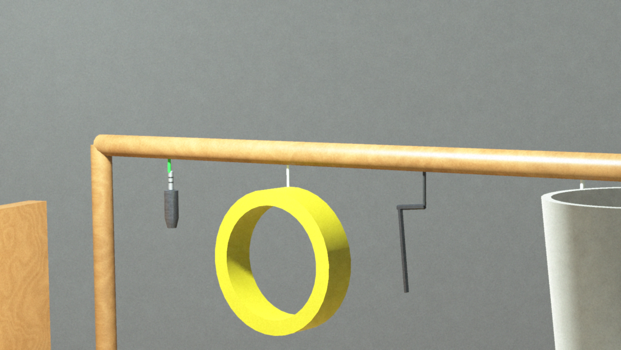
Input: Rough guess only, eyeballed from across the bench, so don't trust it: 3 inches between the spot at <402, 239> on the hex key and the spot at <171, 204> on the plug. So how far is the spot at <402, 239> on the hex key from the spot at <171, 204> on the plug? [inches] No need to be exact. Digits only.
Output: 8
